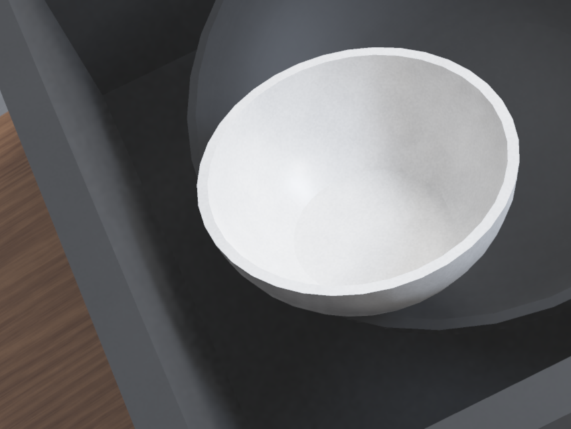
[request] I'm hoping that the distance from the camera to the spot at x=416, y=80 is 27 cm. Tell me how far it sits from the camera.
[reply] around 40.7 cm
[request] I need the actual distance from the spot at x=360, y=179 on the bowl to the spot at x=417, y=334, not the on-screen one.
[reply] around 9.2 cm
